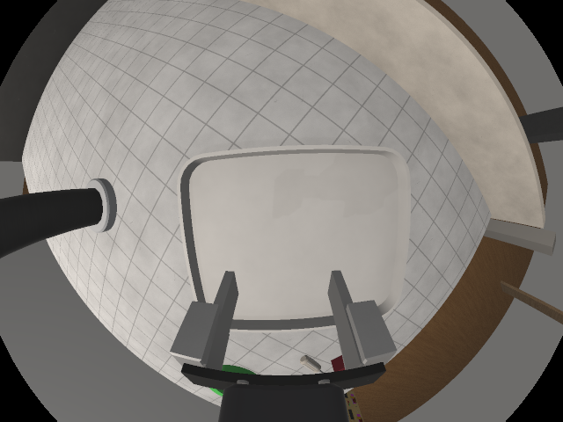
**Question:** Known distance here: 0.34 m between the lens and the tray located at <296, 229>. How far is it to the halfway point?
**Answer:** That would be 0.17 m.

